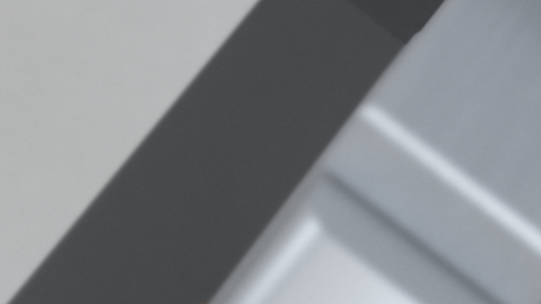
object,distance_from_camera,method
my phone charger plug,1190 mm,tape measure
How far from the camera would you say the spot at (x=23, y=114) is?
About 606 mm
